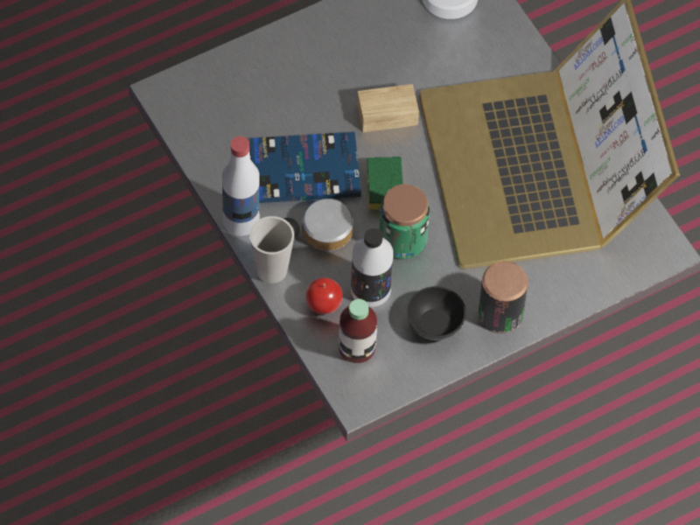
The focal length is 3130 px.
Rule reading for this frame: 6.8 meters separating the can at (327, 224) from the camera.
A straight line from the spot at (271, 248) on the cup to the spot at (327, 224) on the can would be 0.13 meters long.
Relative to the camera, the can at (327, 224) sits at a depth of 6.8 meters.
